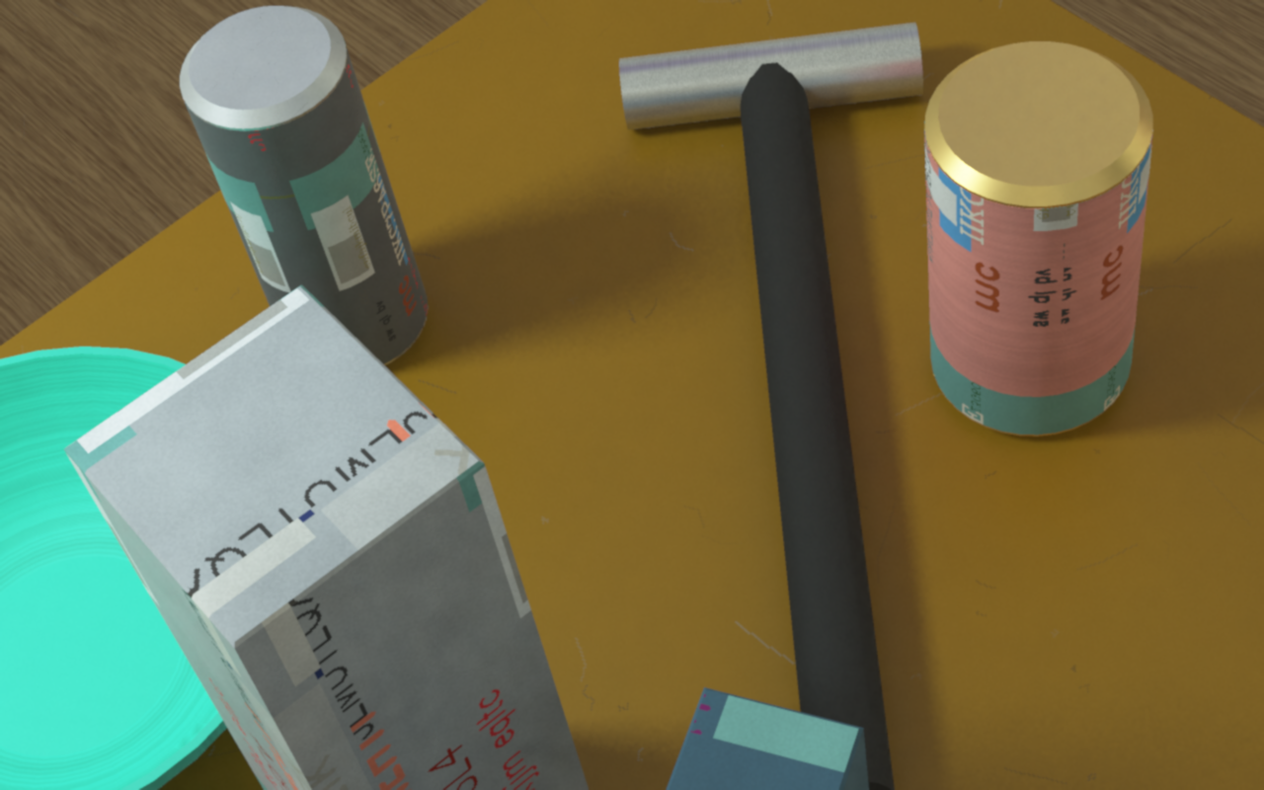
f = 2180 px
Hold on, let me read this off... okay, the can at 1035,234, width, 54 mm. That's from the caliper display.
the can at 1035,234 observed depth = 531 mm
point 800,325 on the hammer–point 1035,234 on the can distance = 96 mm
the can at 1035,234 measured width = 54 mm
